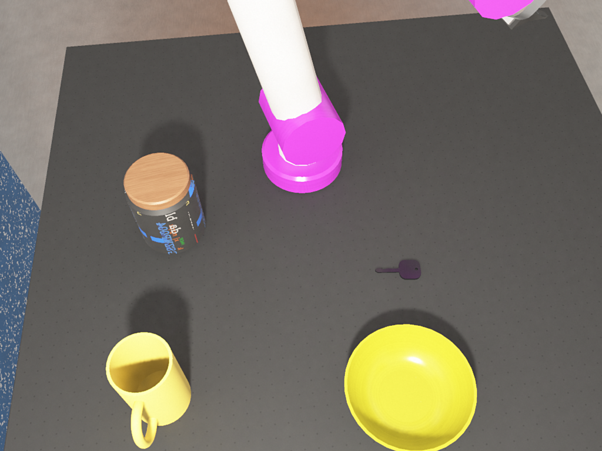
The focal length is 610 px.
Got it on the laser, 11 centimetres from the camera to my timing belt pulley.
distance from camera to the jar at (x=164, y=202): 71.4 centimetres.
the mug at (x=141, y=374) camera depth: 70.3 centimetres.
